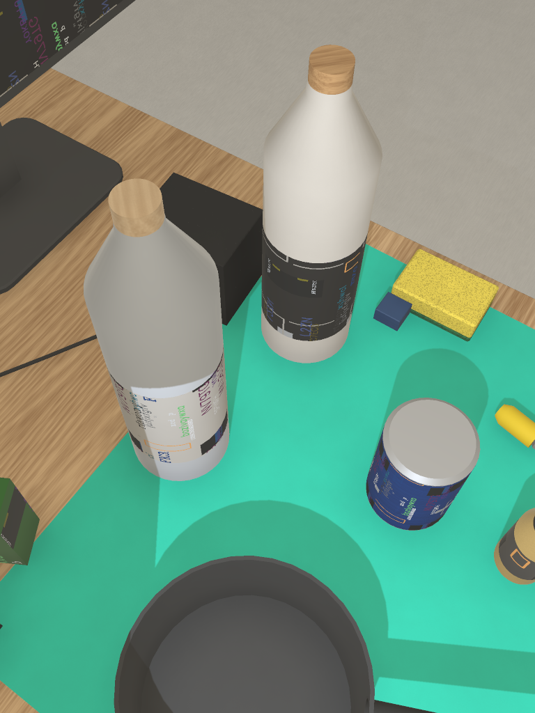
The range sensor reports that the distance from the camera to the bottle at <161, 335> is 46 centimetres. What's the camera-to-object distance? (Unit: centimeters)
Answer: 46 centimetres.
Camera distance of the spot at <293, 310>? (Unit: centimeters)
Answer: 65 centimetres.
